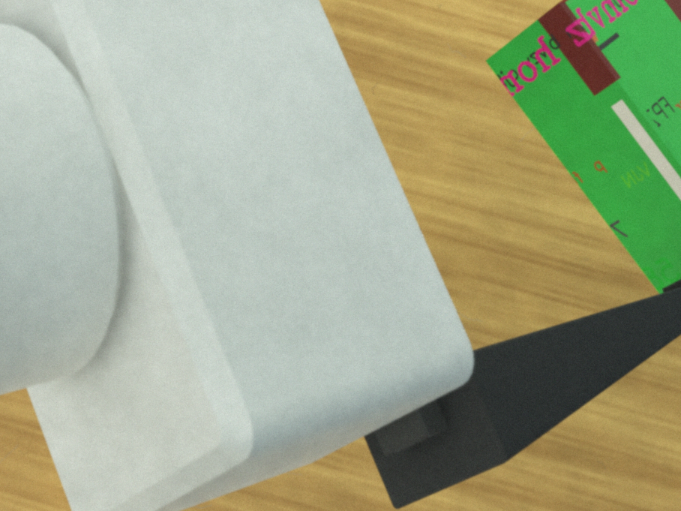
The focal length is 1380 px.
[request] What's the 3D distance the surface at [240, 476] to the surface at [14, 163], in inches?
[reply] approximately 2.6 inches
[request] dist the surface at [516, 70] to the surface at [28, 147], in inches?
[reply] approximately 6.2 inches
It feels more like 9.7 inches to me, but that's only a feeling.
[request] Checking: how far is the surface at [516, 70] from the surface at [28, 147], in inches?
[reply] approximately 6.2 inches
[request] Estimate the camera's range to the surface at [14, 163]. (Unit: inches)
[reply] approximately 7.7 inches
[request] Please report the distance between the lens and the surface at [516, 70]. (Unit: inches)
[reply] approximately 12.8 inches
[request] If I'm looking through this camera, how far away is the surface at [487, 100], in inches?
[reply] approximately 18.8 inches
